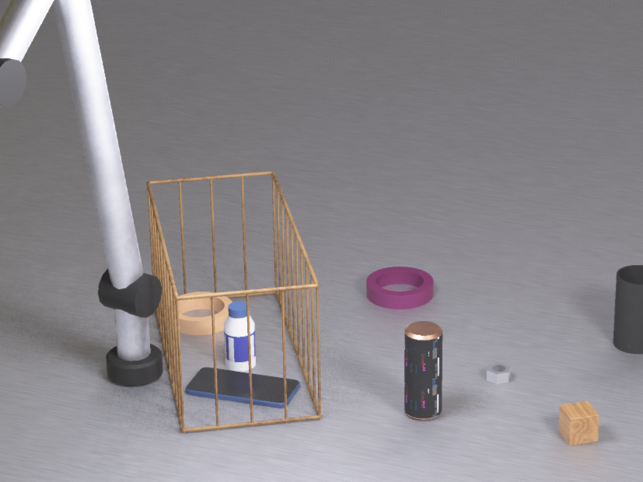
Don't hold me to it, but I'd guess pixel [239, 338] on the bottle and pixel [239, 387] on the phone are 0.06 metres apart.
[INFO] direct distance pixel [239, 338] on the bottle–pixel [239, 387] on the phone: 0.08 metres.
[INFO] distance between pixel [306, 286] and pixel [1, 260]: 0.78 metres.
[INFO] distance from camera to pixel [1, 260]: 3.37 metres.
